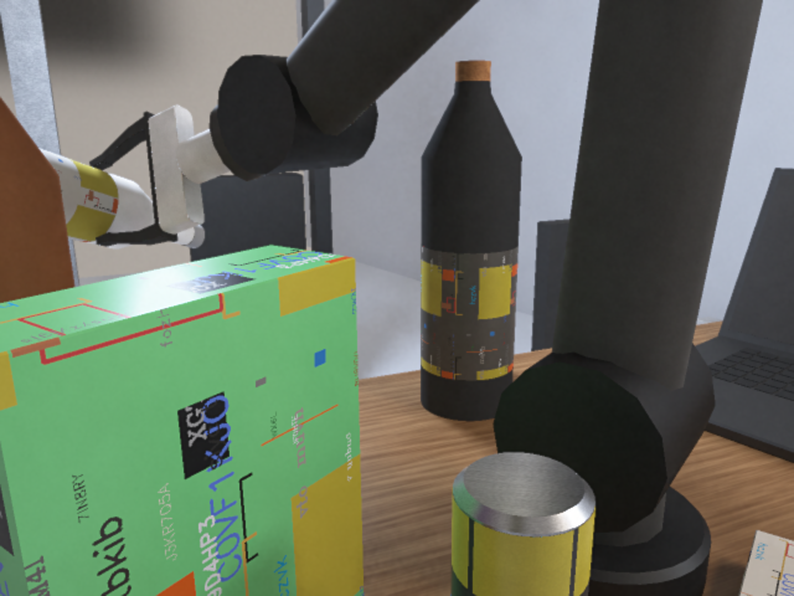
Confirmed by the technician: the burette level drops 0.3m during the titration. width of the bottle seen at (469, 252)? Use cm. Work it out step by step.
Depth ≈ 57.1 cm
Endpoints: (421, 240), (517, 240)
Apparent size = 517 − 421 = 96 px
Focal length ≈ 650 px
Physical size = depth × apparent size / focal length = 57.1 × 96 / 650 = 8.4 cm
